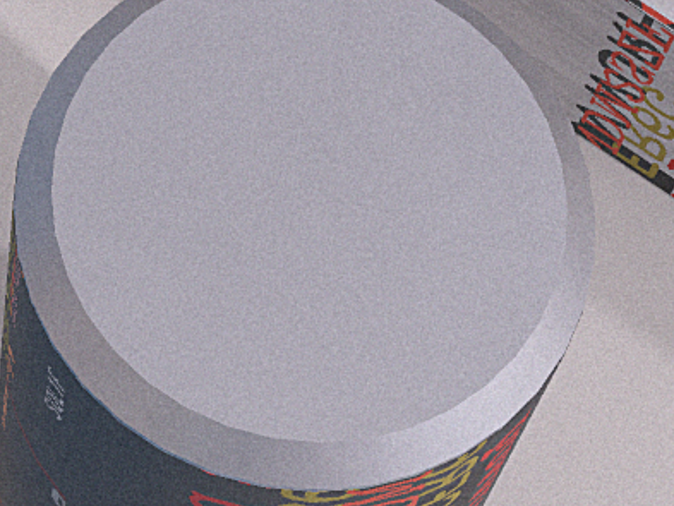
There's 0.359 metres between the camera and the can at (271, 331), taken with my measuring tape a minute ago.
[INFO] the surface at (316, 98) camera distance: 0.37 metres
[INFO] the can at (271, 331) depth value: 0.359 metres
